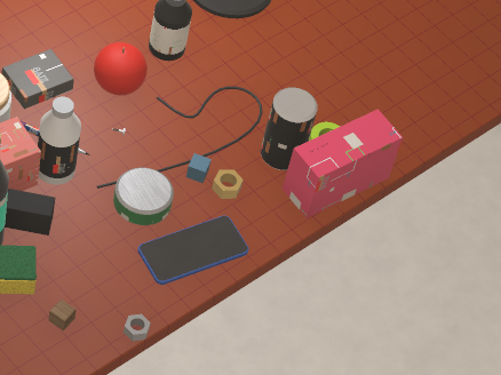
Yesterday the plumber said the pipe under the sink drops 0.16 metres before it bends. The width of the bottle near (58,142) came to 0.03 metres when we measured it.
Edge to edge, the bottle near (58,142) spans 0.03 metres.
